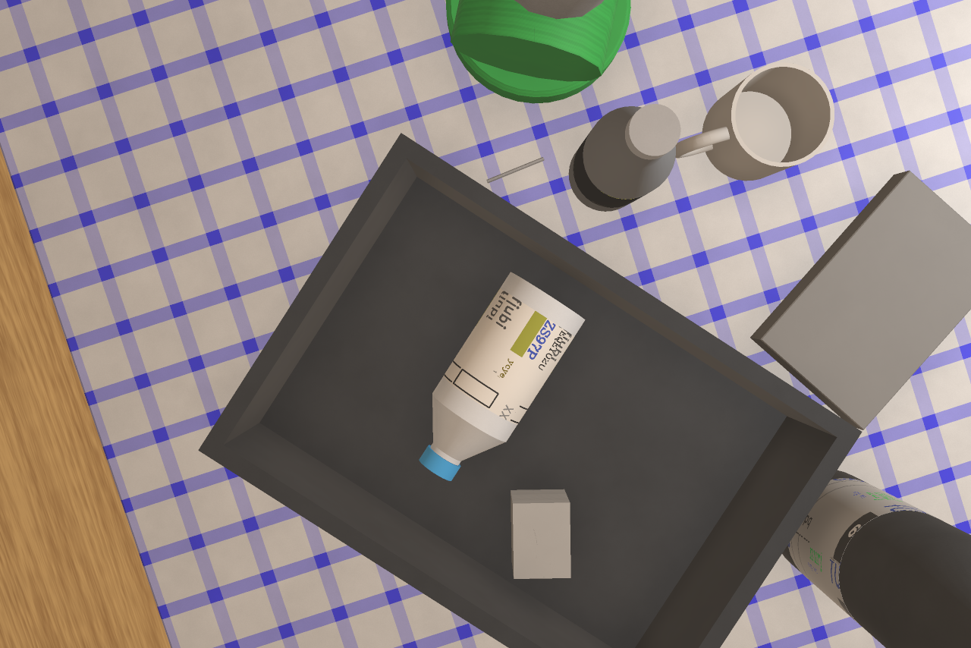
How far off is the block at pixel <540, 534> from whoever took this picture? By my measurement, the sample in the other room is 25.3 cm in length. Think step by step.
True size ≈ 6.8 cm
Edge pixels: (540, 489), (541, 577)
Apparent size = √((541 - 540)² + (577 - 489)²) = 88 px
Focal length ≈ 1030 px
Distance = focal length × true size / apparent size = 1030 × 6.8 / 88 = 79.6 cm
